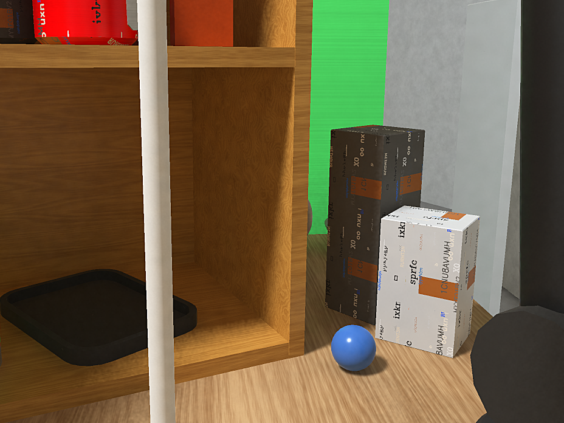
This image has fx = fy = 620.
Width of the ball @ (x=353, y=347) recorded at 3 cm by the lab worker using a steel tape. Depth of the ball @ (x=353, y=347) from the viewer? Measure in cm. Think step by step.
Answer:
Physical size = 3.0 cm (your figure)
Endpoints: (331, 348), (375, 348)
Size in pixels = 375 - 331 = 44 px
Distance = focal length * physical size / size in pixels = 620 * 3.0 / 44 = 42.3 cm
